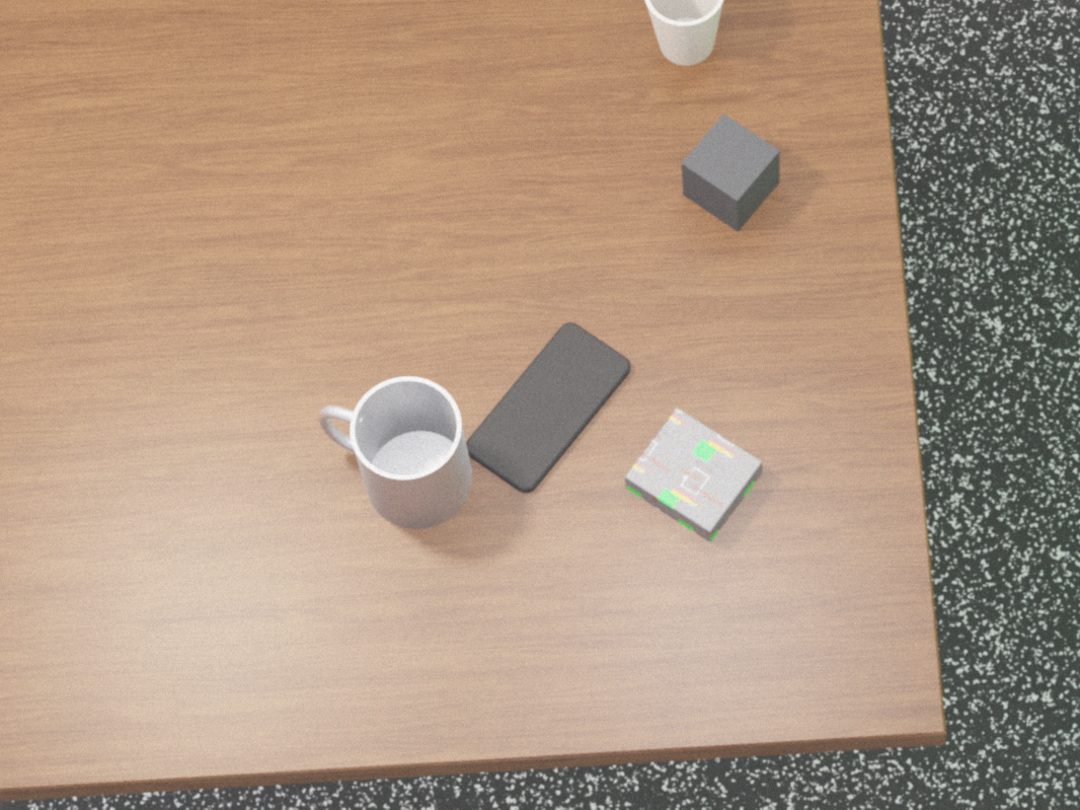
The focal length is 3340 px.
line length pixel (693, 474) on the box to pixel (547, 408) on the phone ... 0.14 m.
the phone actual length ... 0.14 m.
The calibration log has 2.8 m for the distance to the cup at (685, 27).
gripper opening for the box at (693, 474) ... 0.09 m.
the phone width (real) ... 0.07 m.
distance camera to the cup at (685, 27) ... 2.8 m.
